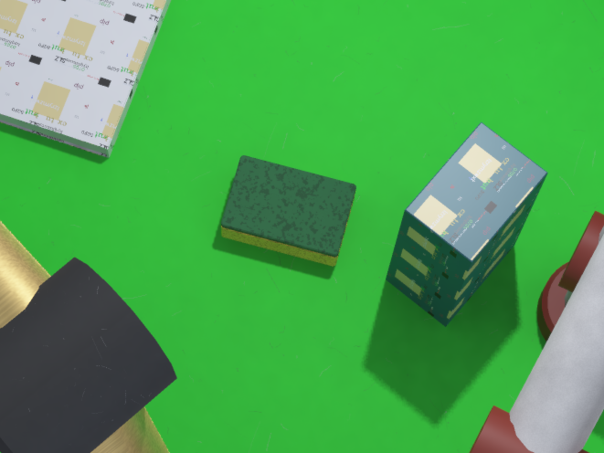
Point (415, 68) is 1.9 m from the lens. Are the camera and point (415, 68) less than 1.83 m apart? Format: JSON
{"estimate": false}

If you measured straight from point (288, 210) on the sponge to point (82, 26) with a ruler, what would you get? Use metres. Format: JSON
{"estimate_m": 0.27}

